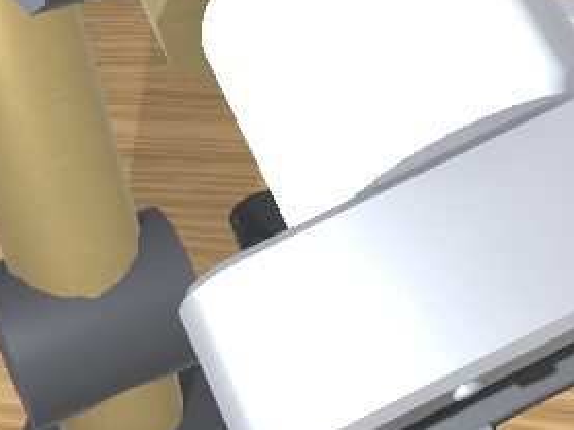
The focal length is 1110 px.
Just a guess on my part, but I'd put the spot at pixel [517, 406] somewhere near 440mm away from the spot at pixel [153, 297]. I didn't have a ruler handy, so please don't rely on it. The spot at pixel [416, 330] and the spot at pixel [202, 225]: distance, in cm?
79.9

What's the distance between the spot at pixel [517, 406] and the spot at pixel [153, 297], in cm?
47.4

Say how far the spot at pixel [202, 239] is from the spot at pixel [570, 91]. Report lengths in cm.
77.7

